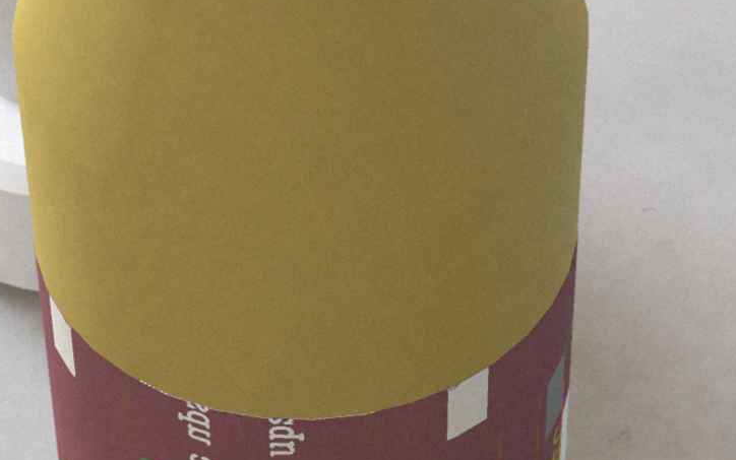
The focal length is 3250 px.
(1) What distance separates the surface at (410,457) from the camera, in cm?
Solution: 43.7 centimeters
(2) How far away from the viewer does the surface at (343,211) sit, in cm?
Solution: 40.1 centimeters
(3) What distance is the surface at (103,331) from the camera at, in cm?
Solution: 43.1 centimeters
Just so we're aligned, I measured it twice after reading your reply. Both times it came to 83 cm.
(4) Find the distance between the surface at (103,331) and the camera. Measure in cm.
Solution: 83 centimeters
